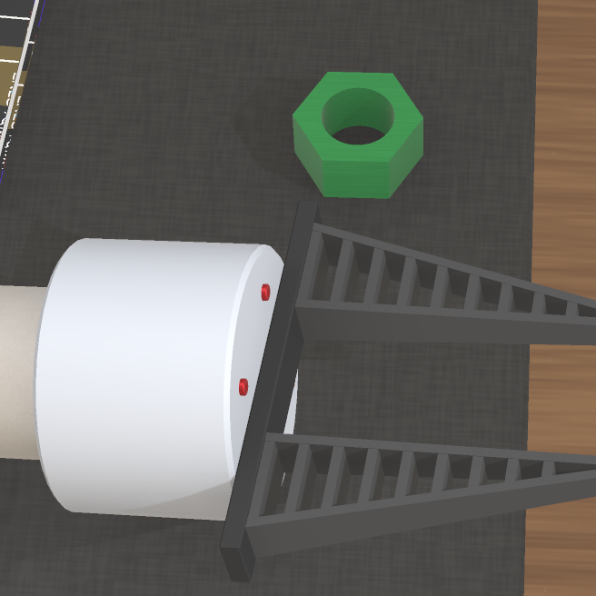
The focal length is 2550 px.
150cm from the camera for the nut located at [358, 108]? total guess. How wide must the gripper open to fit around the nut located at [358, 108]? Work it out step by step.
Distance: about 86.7 cm
Edges: (293, 135), (422, 135)
Size in the image = 422 - 293 = 129 px
True size = distance * size in the image / focal length = 86.7 * 129 / 2550 = 4.4 cm
